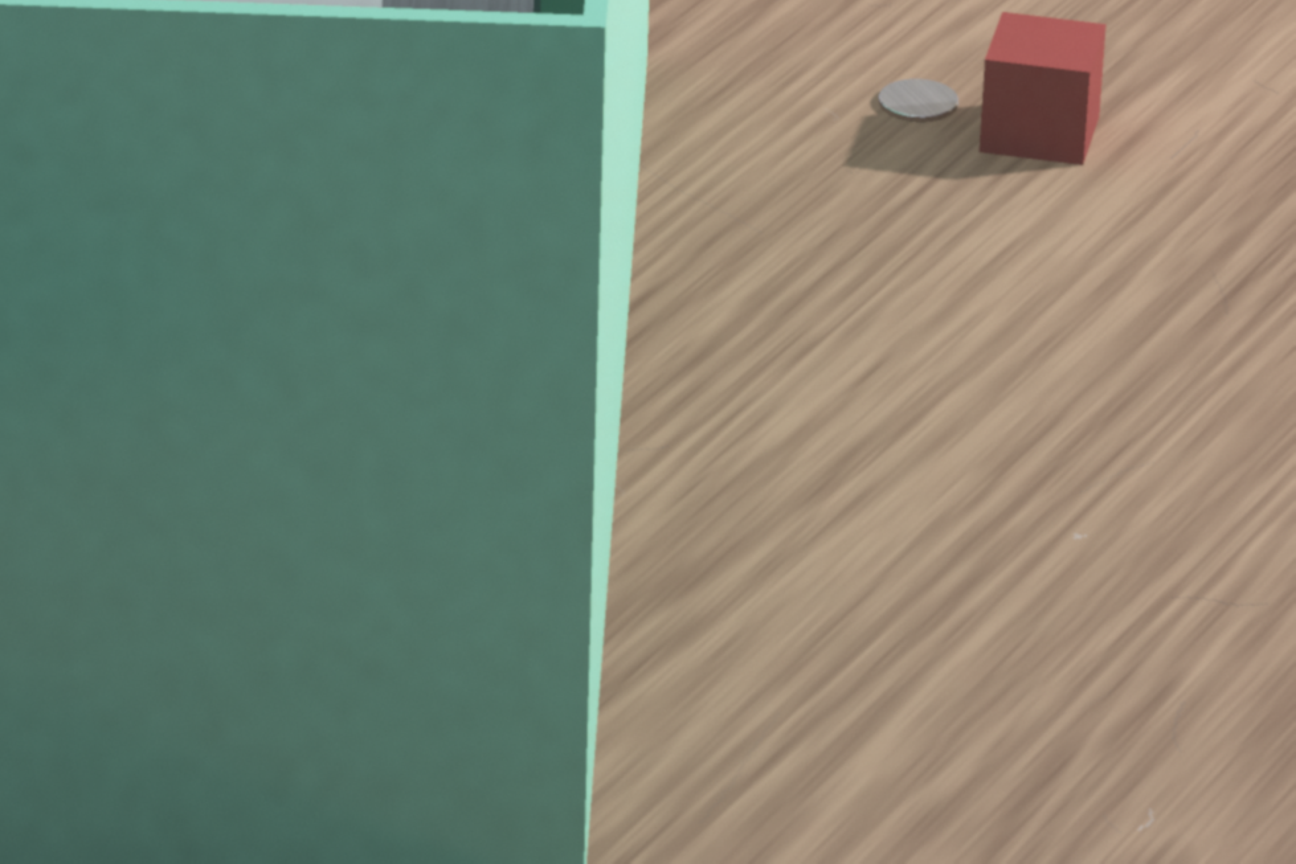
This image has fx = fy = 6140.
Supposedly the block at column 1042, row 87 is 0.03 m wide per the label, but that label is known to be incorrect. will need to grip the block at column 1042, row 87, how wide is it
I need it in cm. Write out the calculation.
Depth ≈ 166.1 cm
Endpoints: (983, 81), (1100, 95)
Apparent size = sqrt((1100 - 983)^2 + (95 - 81)^2) = 118 px
Physical size = depth * apparent size / focal length = 166.1 * 118 / 6140 = 3.2 cm
